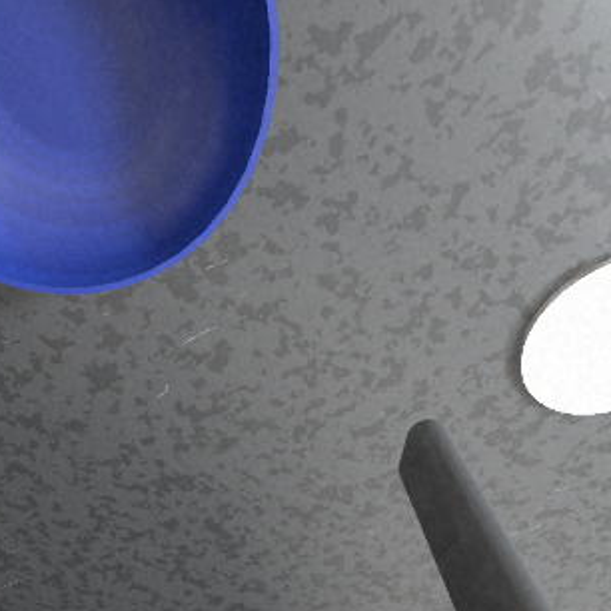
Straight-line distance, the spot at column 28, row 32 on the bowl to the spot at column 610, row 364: 324 mm.
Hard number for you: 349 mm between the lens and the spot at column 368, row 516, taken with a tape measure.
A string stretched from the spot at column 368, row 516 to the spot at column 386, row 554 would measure 45 mm.
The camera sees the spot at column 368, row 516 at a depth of 349 mm.
